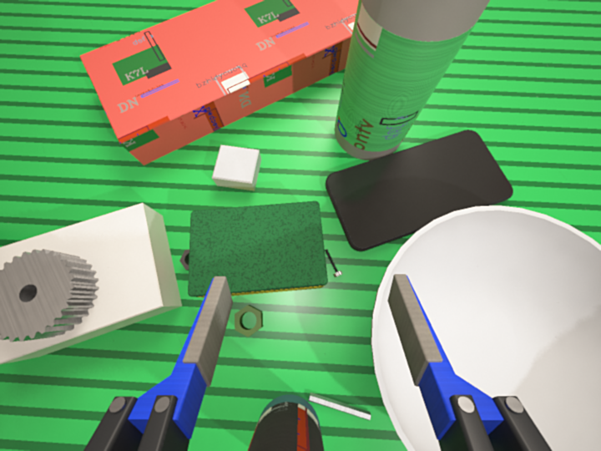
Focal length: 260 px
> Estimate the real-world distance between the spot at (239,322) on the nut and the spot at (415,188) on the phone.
Around 179mm.
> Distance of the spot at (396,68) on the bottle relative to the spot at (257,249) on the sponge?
Around 138mm.
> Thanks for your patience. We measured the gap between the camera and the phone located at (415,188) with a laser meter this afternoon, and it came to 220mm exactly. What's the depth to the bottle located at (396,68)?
Around 146mm.
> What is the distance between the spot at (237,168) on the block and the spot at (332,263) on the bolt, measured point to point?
Around 109mm.
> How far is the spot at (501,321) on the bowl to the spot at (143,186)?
Around 304mm.
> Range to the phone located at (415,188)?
220mm.
